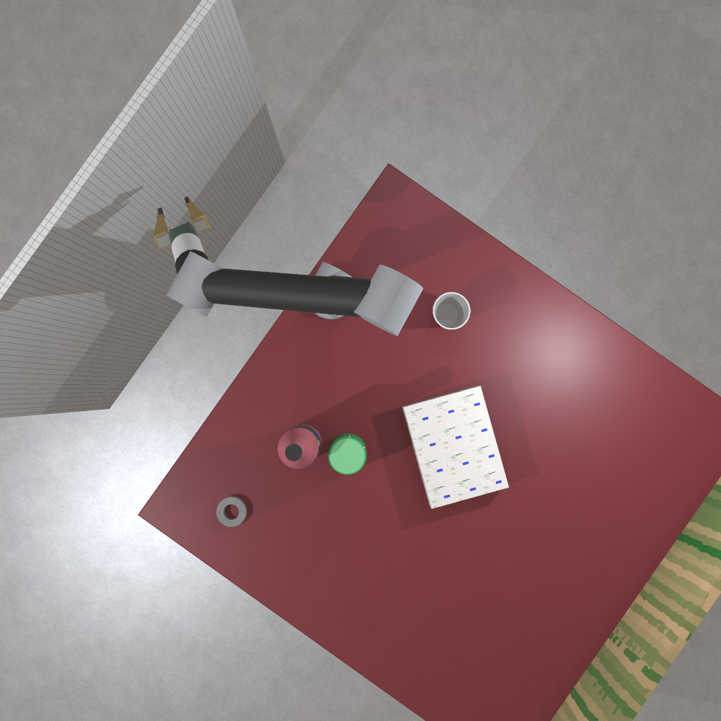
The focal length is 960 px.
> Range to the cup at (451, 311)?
about 6.6 feet
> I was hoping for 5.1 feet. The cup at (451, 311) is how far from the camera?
about 6.6 feet
